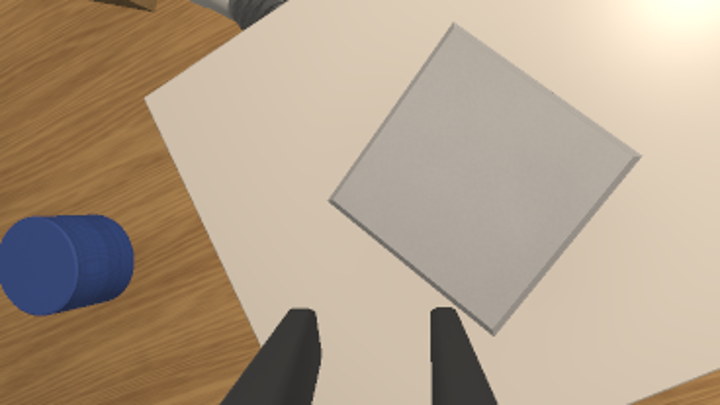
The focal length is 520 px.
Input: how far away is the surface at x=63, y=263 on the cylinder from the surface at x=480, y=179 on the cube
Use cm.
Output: 21.9 cm
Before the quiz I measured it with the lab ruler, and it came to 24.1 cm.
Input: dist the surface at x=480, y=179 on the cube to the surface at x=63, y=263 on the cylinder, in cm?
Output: 24.1 cm
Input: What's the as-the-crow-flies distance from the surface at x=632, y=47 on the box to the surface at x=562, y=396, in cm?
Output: 11.9 cm
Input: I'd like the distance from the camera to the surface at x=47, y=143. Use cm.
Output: 33.7 cm
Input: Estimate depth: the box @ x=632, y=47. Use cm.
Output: 16.1 cm
